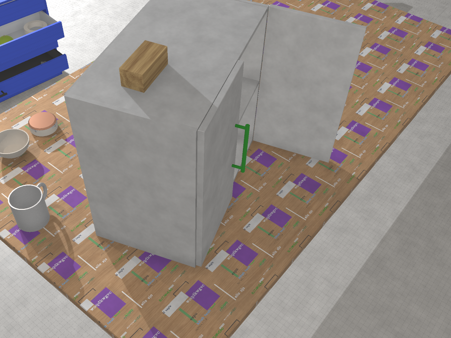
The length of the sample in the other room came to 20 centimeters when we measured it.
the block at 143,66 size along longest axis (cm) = 12.1
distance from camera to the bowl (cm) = 156.6
